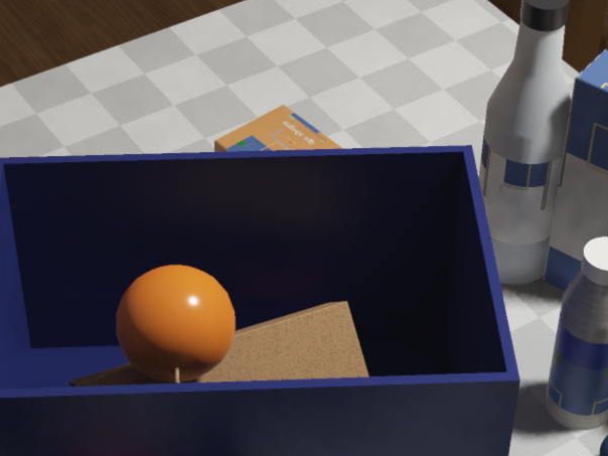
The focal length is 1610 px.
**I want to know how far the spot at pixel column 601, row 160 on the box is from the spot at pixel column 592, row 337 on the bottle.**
13.2 centimeters

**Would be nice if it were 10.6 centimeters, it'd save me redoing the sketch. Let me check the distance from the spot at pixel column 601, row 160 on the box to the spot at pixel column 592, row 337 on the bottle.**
13.2 centimeters

